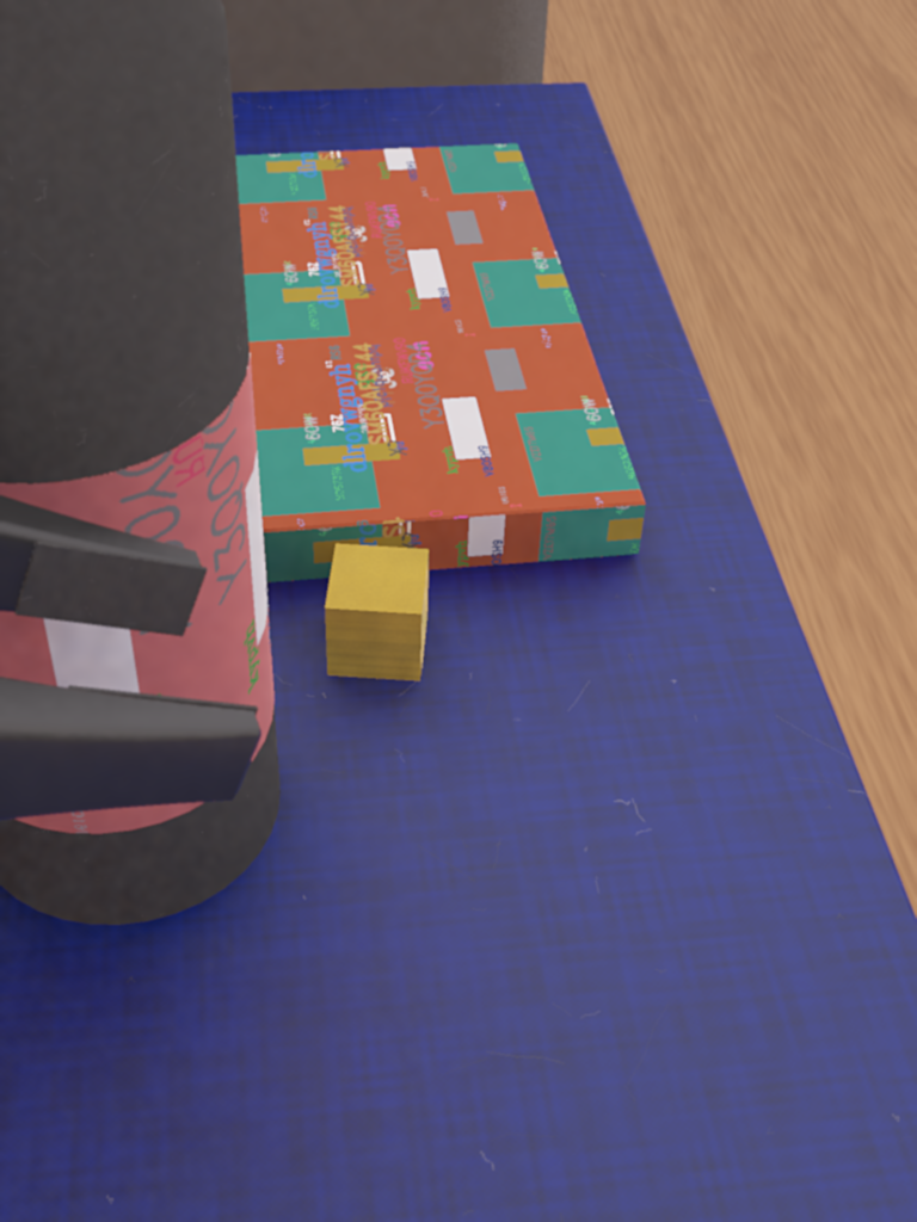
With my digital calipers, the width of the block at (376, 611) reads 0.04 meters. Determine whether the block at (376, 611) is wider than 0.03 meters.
Yes.

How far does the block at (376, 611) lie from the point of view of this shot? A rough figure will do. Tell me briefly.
Depth: 0.64 meters.

